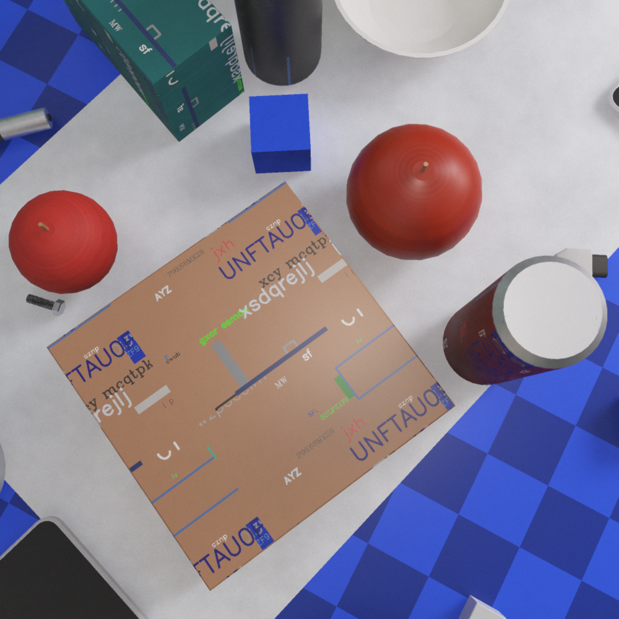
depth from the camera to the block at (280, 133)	43.9 cm
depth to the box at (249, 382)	39.3 cm
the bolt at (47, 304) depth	45.2 cm
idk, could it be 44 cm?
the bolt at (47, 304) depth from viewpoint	45.2 cm
